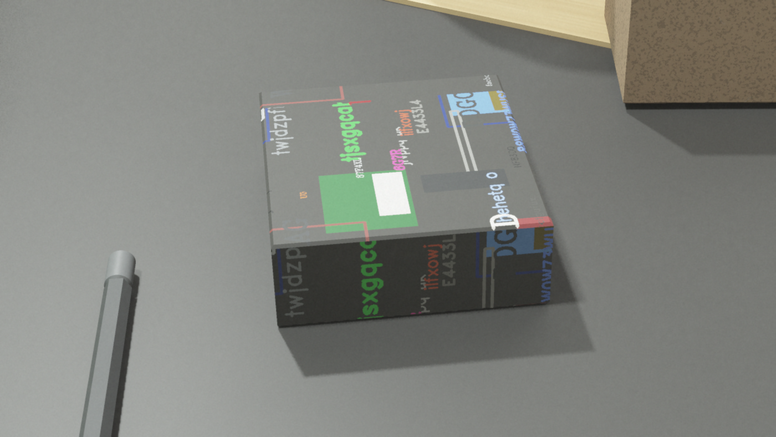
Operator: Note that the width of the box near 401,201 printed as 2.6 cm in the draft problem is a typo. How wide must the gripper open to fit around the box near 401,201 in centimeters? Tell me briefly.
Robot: Approximately 7.4 cm.
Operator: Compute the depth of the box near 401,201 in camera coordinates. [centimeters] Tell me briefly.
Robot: Somewhere near 38.4 cm.
